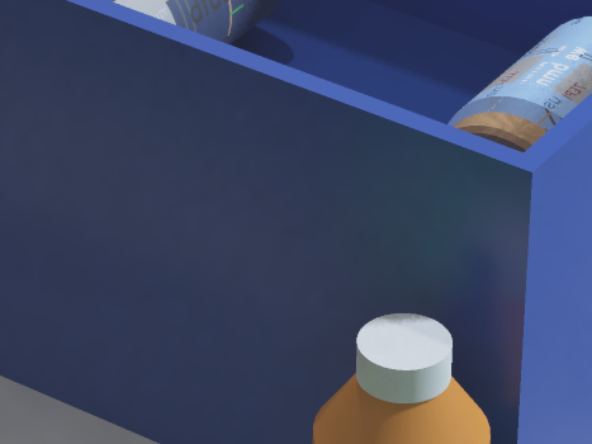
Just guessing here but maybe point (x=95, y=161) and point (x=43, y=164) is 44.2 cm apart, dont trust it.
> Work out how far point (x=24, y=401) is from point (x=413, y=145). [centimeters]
Looks like 22.5 centimetres.
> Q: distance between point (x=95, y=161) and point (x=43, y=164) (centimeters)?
Around 2.4 centimetres, point to point.
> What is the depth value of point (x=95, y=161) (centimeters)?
Roughly 121 centimetres.
